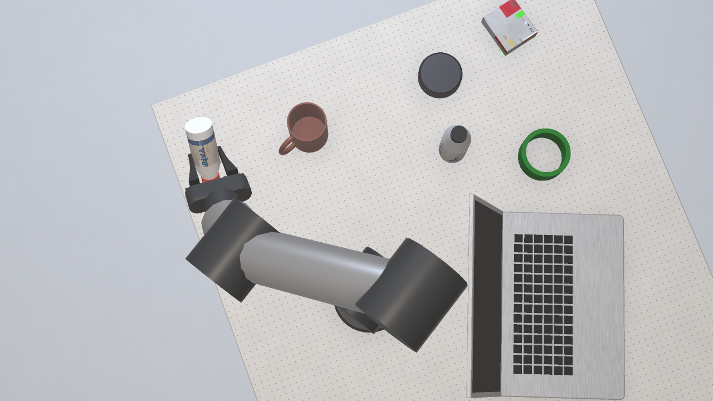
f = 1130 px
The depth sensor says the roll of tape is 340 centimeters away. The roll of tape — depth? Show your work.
Distance ≈ 340.0 cm (given)
Answer: 340.0 cm
